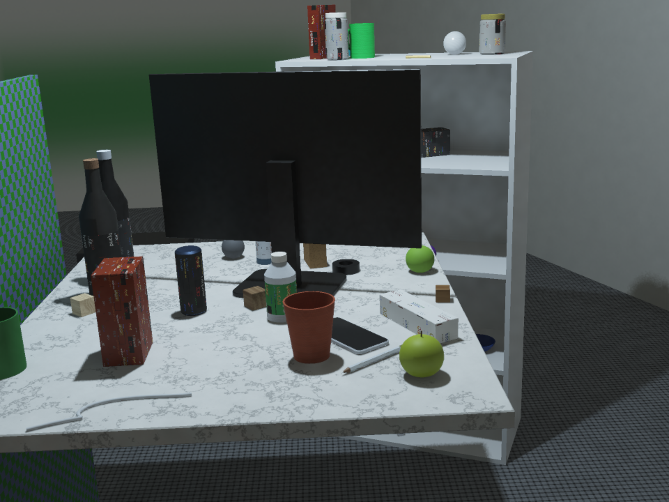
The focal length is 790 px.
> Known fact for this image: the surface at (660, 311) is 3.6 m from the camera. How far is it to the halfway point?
1.8 m
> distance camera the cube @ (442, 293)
around 1.59 m
